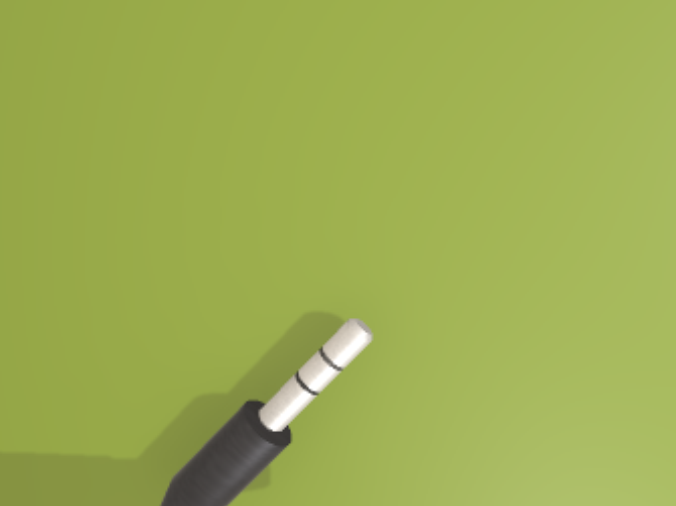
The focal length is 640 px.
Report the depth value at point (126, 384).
14.8 cm

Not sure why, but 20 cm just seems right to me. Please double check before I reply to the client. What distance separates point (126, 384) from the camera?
14.8 cm

